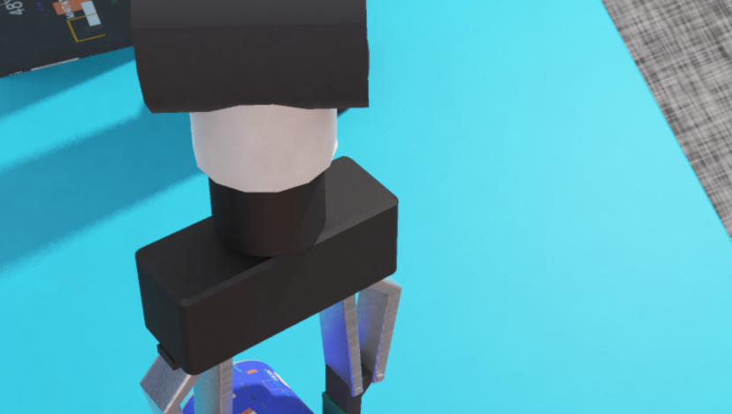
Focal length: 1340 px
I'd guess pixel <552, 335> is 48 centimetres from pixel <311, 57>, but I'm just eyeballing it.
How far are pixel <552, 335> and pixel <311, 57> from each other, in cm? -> approximately 63.7 cm
